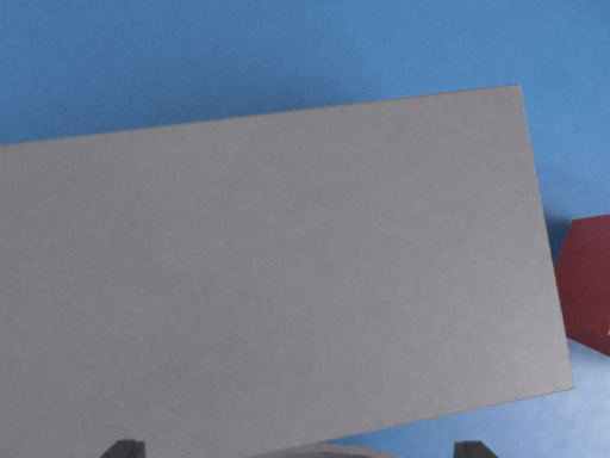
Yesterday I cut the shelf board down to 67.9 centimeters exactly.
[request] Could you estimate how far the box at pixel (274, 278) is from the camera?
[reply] about 18.6 centimeters
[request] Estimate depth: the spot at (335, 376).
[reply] about 18.6 centimeters
